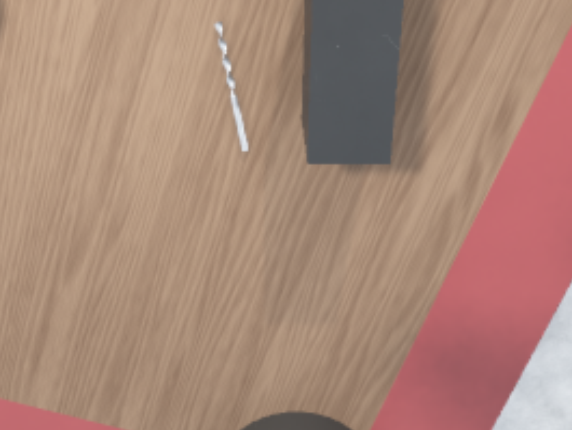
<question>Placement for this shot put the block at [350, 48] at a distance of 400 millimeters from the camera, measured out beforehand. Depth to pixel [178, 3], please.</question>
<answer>About 456 millimeters</answer>
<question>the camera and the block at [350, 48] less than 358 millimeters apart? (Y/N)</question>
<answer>N</answer>
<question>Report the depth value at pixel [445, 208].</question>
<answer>About 525 millimeters</answer>
